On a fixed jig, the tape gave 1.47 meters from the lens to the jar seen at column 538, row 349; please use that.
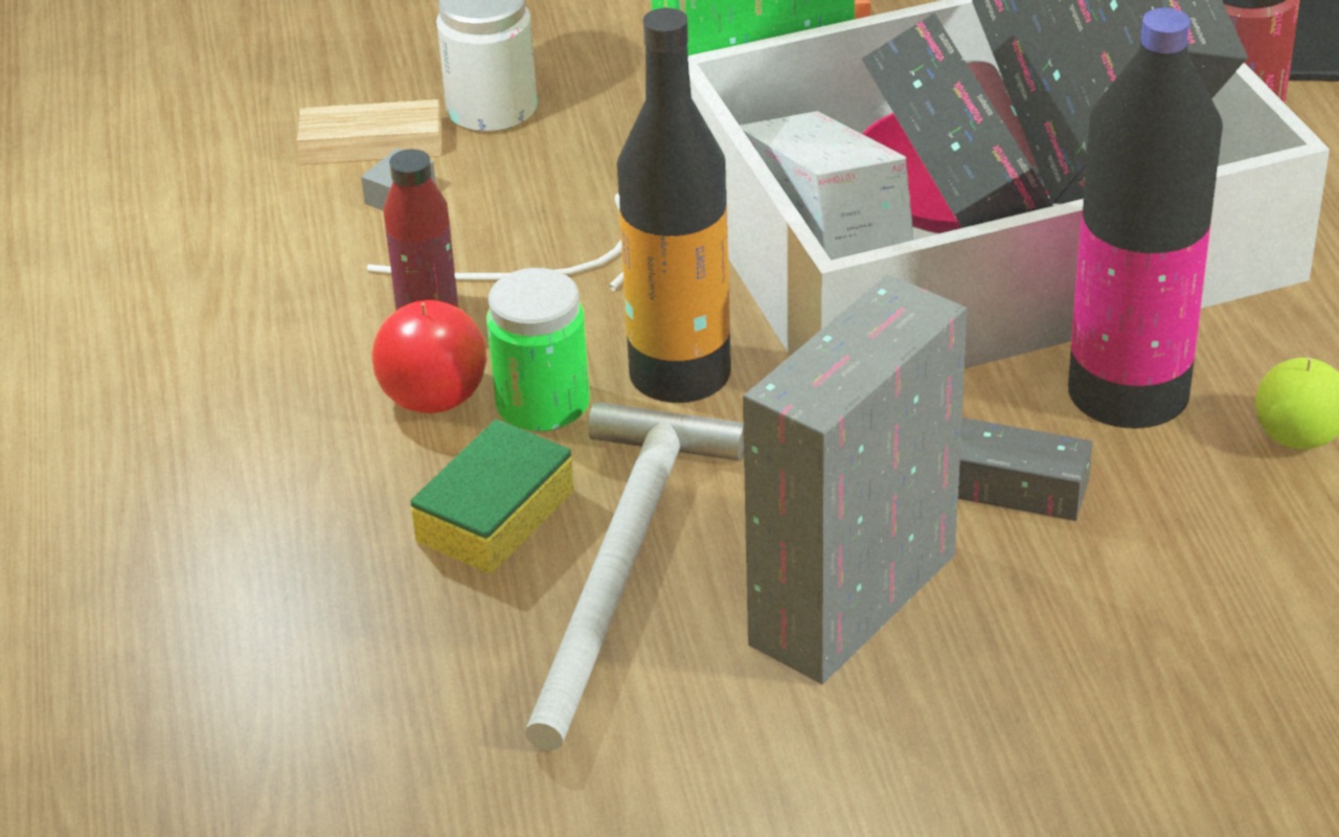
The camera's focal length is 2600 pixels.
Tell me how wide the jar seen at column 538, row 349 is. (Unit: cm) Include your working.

Distance from the camera = 147.0 cm (given)
Opposite edges: (491, 354), (585, 345)
Span in the image = sqrt((585 - 491)^2 + (354 - 345)^2) = 94 px
Real span = distance from the camera * span in the image / focal length = 147.0 * 94 / 2600 = 5.3 cm
